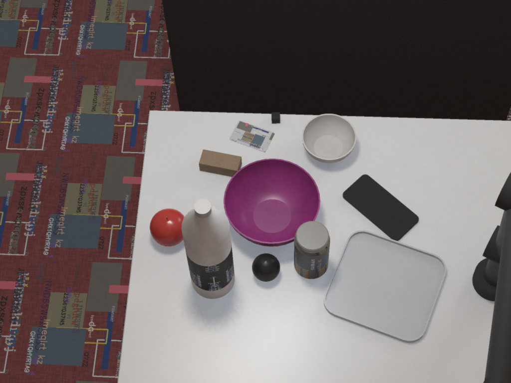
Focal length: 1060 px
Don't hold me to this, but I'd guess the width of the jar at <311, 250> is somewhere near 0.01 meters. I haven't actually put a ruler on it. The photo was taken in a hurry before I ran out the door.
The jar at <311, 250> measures 0.07 meters across.
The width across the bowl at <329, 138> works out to 0.11 meters.
